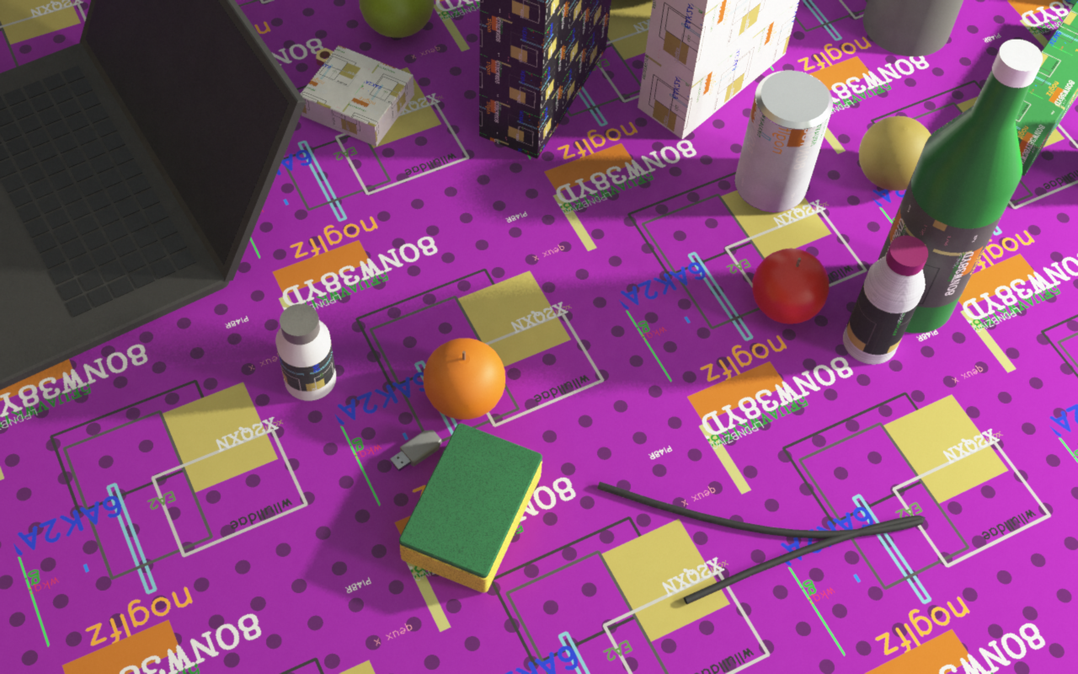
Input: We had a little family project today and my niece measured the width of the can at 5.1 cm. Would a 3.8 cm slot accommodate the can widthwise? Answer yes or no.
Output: no
